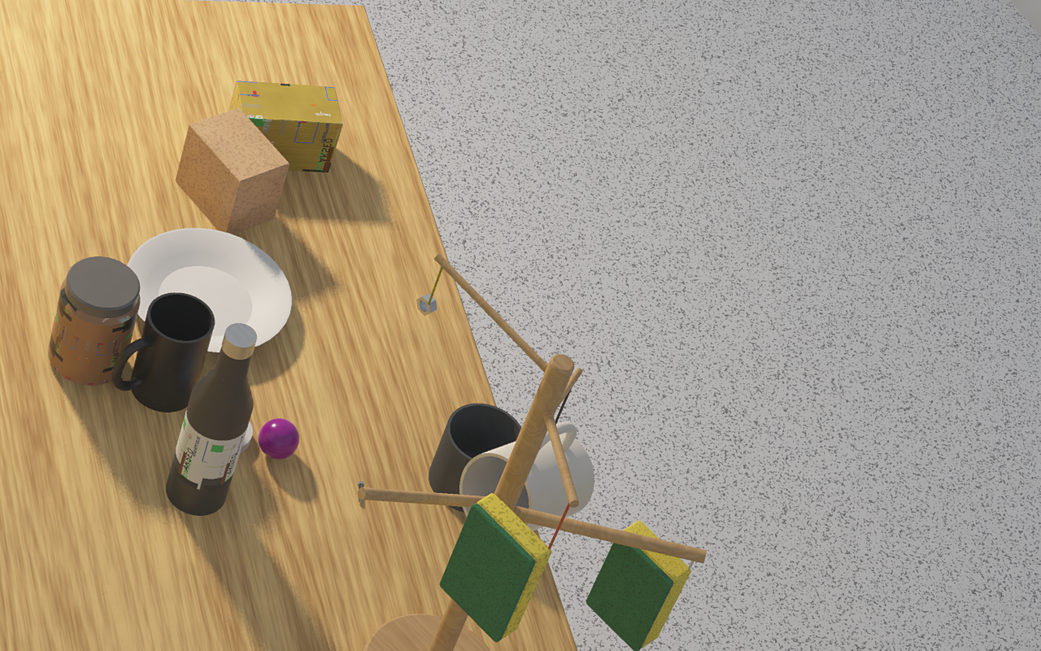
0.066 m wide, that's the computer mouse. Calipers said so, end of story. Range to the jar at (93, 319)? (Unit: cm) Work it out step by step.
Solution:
True size ≈ 7.6 cm
Edge pixels: (56, 311), (133, 330)
Size in pixels = √((133 − 56)² + (330 − 311)²) = 79 px
Focal length ≈ 2570 px
Depth = focal length × true size / size in pixels = 2570 × 7.6 / 79 = 247.2 cm
